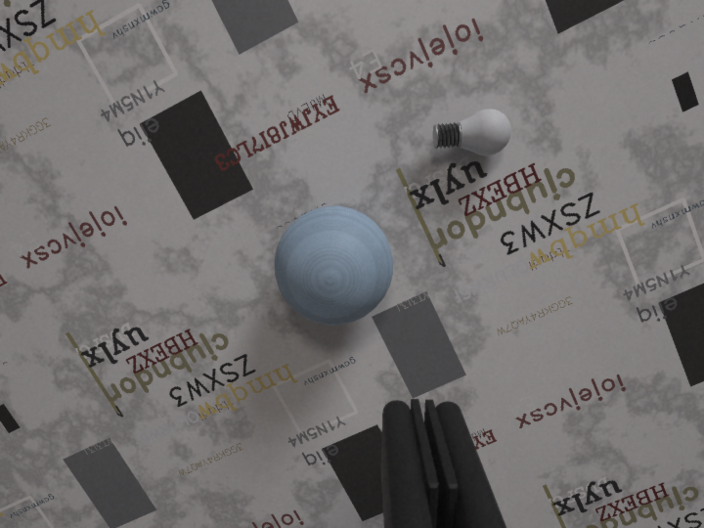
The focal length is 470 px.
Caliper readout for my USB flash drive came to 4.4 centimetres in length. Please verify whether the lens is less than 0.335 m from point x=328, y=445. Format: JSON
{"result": true}
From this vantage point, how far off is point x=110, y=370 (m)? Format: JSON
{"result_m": 0.269}
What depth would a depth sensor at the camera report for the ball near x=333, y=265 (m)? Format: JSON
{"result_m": 0.196}
